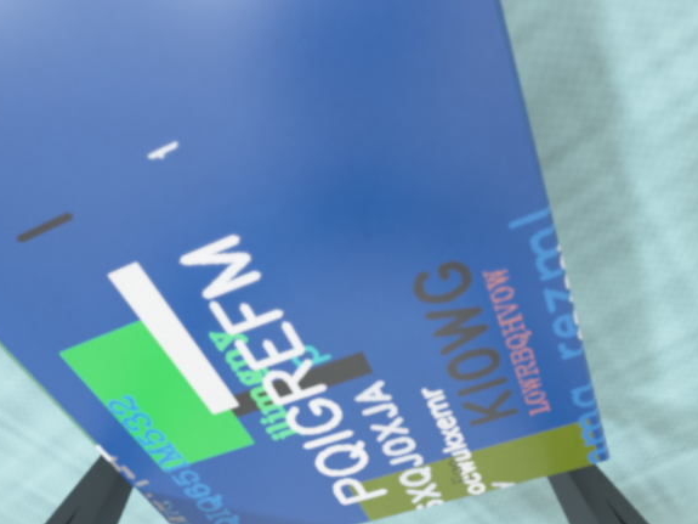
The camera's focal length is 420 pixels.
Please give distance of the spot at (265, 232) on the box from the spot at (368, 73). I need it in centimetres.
2.1 centimetres
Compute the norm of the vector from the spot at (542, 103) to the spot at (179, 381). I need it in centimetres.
7.2 centimetres
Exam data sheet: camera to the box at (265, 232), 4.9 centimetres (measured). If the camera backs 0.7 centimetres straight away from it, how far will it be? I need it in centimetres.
5.6 centimetres
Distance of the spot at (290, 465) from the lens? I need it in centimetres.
6.7 centimetres
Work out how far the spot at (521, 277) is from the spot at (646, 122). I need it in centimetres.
4.4 centimetres
